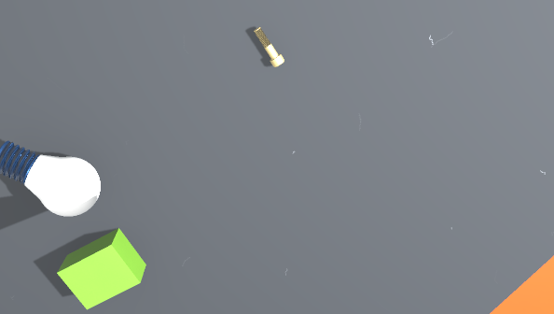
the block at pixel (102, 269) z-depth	0.289 m
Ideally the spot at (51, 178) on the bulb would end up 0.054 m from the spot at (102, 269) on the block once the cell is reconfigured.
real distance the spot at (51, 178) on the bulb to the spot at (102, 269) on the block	0.059 m
